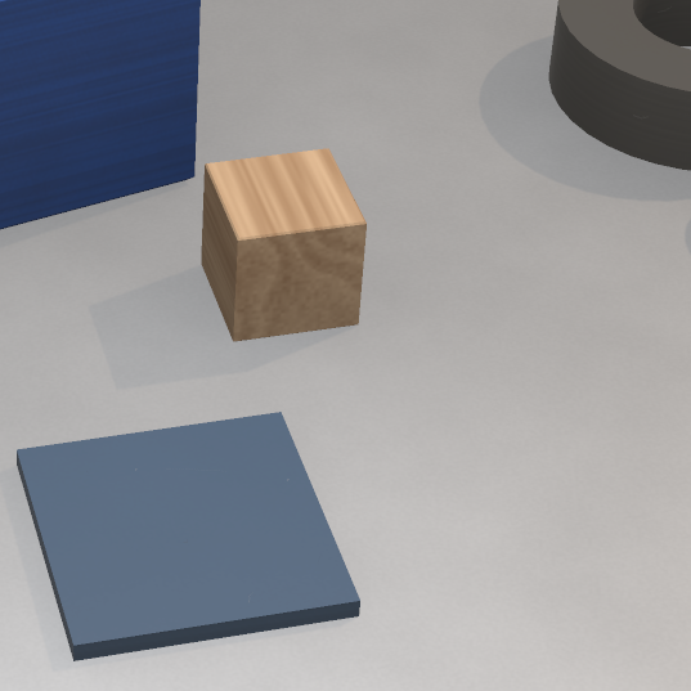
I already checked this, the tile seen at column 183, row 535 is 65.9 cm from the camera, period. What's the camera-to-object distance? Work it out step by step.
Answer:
Depth = 65.9 cm (from the question)
So the depth is 65.9 cm.
